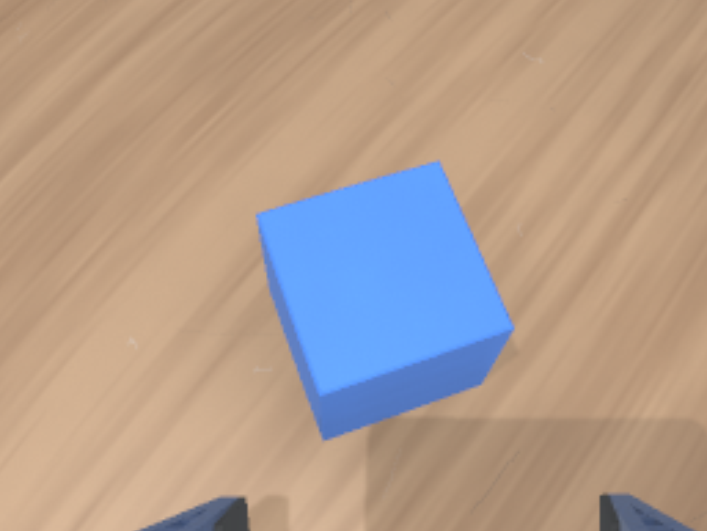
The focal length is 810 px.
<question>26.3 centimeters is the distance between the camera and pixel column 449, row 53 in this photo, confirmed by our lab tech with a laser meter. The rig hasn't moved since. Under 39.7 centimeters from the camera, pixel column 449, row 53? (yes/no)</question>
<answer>yes</answer>
